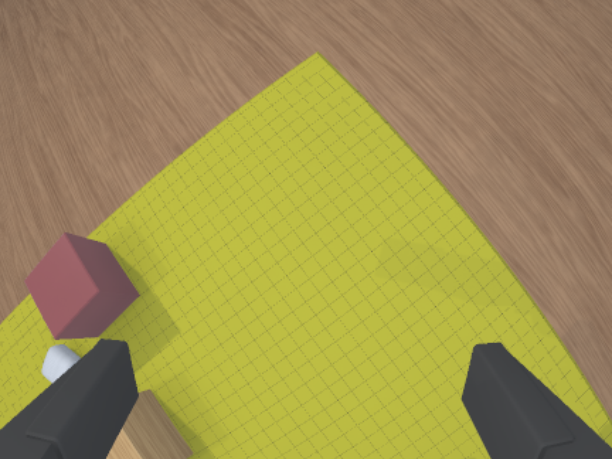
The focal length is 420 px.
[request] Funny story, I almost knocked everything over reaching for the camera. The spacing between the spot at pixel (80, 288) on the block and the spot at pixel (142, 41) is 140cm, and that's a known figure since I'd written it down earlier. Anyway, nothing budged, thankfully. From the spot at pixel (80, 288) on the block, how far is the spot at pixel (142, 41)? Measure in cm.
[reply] 140cm
